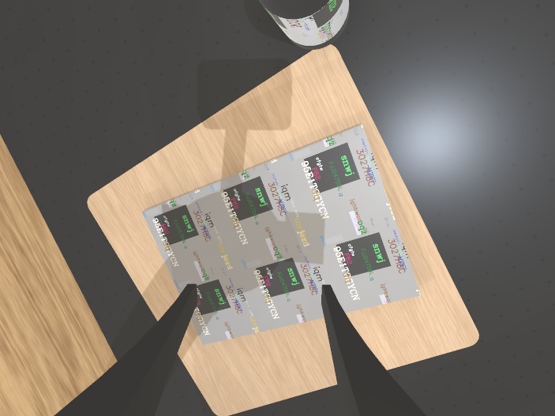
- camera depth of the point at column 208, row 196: 0.321m
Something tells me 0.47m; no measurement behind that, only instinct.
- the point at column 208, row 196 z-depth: 0.321m
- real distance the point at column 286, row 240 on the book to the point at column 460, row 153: 0.165m
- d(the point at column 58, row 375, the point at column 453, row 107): 0.729m
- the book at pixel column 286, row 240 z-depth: 0.313m
